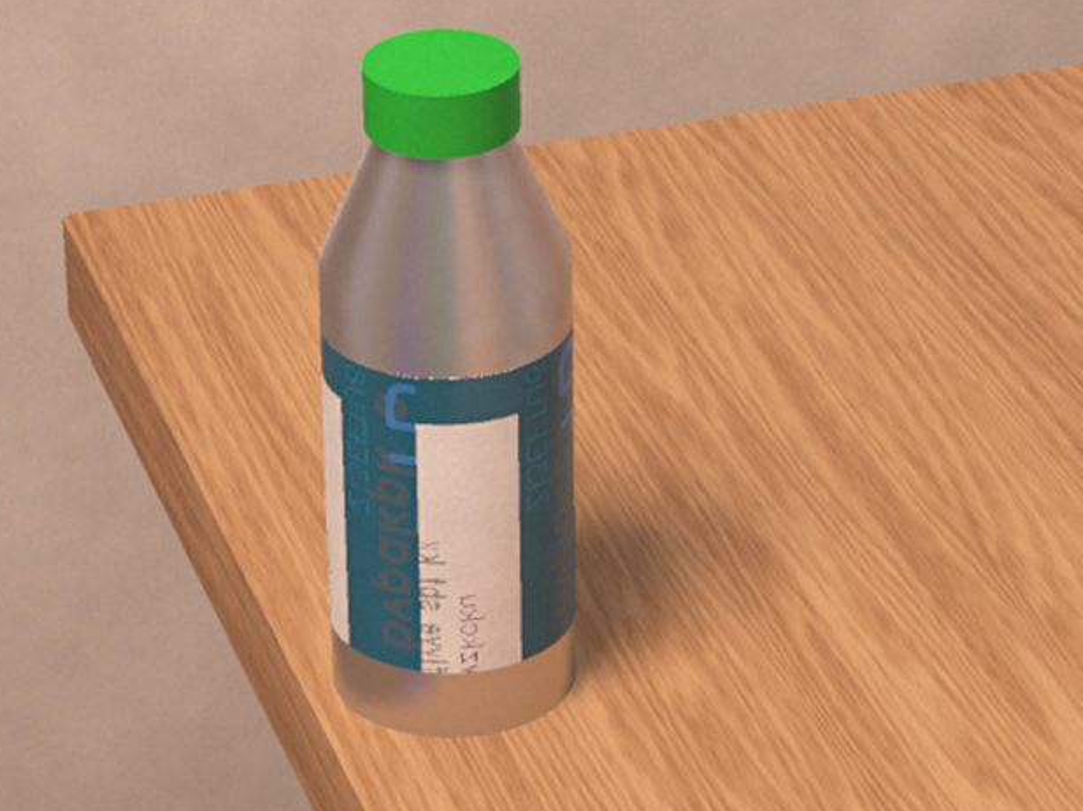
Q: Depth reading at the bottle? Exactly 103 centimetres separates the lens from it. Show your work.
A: Depth = 103.0 cm (given)
Answer: 103.0 cm
